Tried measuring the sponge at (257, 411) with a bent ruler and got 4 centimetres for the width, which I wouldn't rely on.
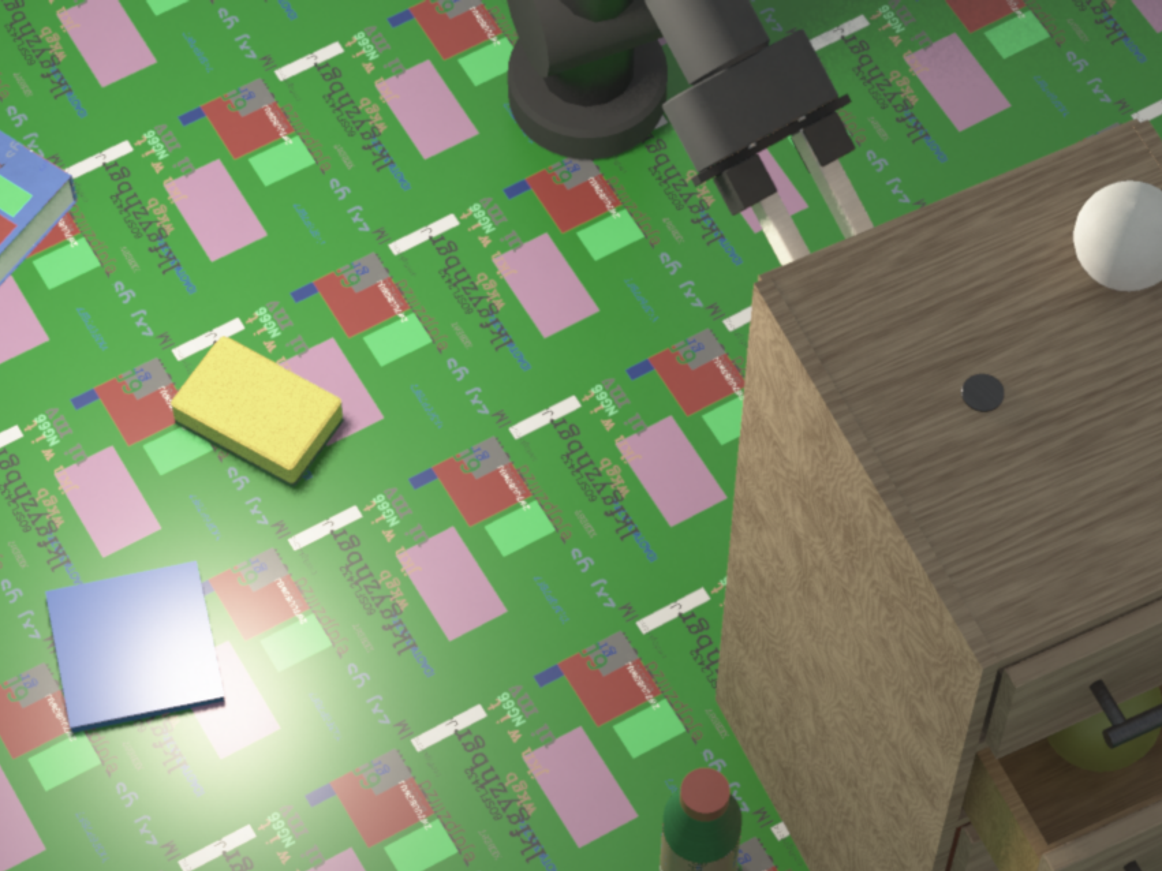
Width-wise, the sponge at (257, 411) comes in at 7 centimetres.
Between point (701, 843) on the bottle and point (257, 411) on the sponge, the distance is 46 centimetres.
